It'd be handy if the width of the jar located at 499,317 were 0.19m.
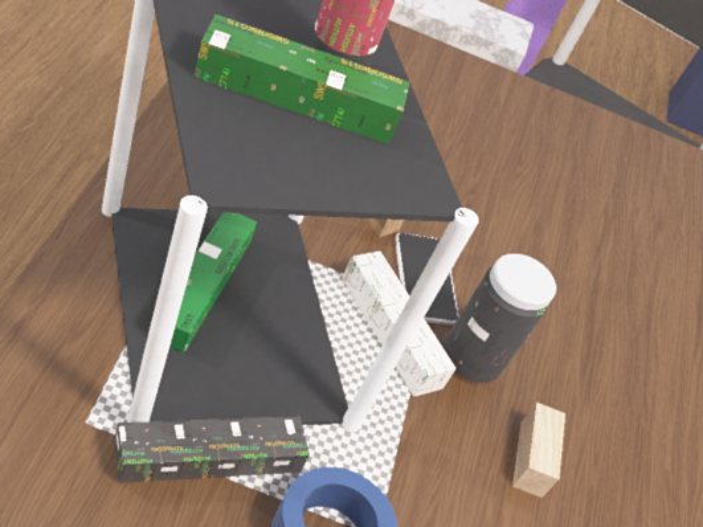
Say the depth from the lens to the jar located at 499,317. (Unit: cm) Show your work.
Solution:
Physical size ≈ 7.6 cm
Opposite edges: (470, 298), (526, 338)
Size in the image = √((526 − 470)² + (338 − 298)²) = 69 px
Focal length ≈ 970 px
Distance from the camera = focal length × physical size / size in the image = 970 × 7.6 / 69 = 106.8 cm
